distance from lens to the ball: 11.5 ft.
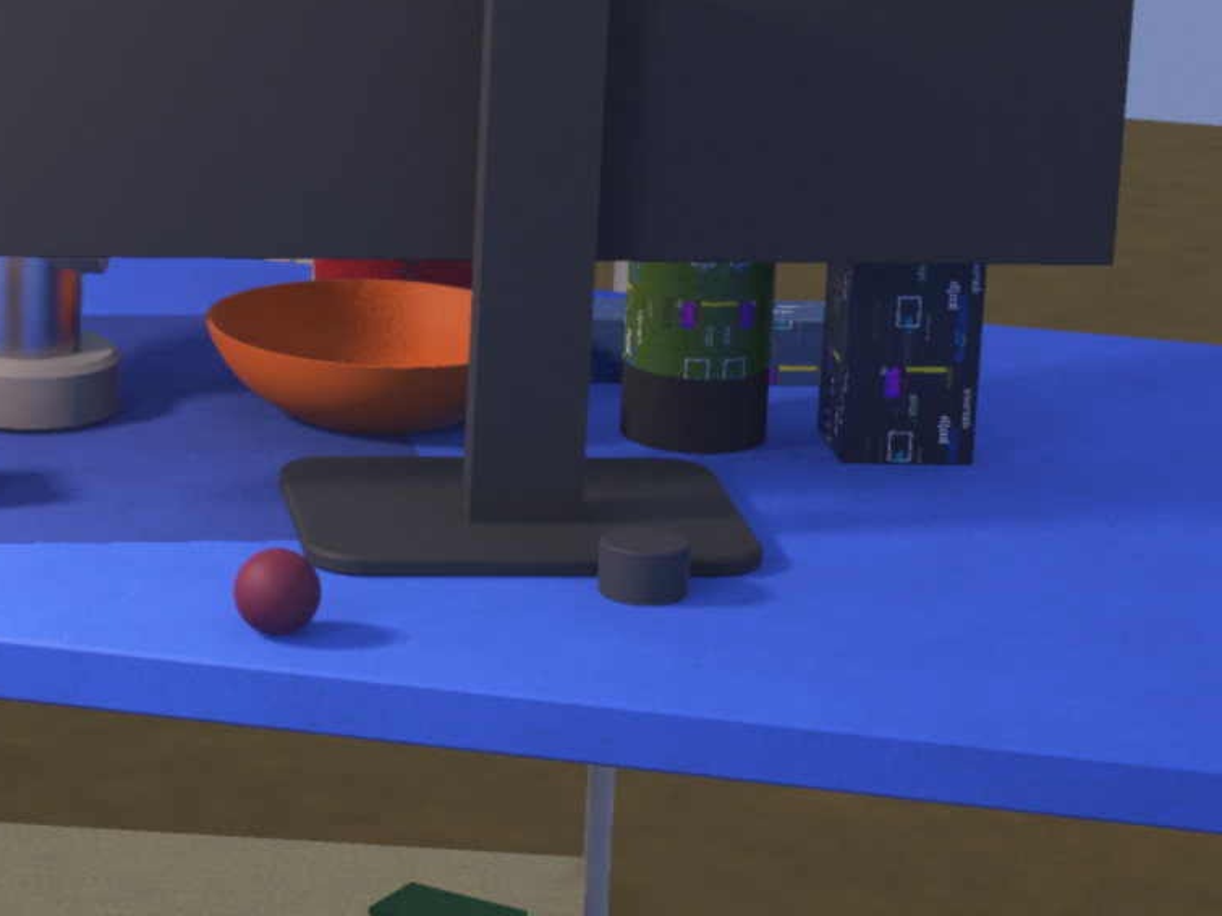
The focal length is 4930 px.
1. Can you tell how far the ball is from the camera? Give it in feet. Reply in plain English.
Relative to the camera, the ball sits at a depth of 11.5 ft.
